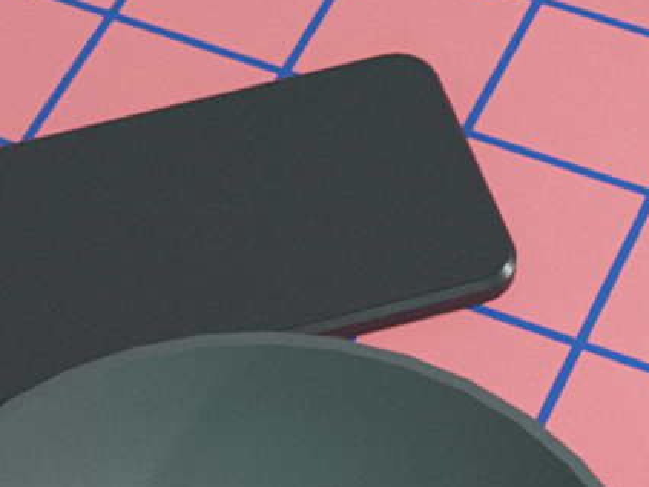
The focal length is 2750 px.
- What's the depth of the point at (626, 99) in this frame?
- 637mm.
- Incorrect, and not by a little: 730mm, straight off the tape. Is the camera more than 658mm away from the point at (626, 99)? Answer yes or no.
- Yes.
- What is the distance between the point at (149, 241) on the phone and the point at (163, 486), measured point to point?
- 84mm.
